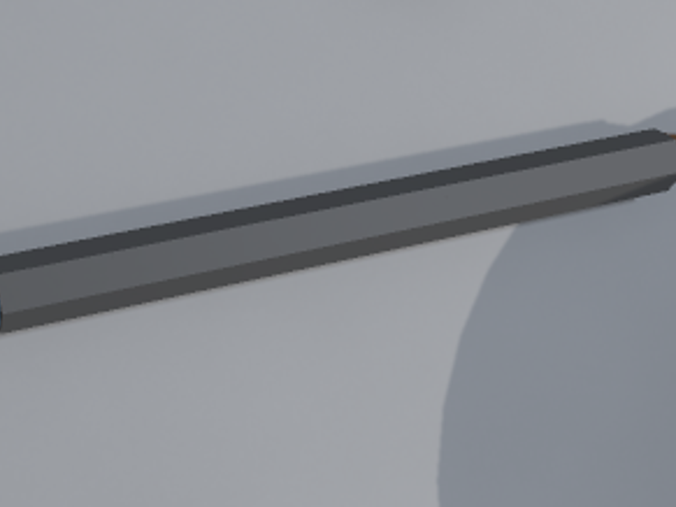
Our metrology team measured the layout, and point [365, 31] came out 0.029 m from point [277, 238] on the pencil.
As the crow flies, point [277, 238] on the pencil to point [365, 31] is 0.029 m.
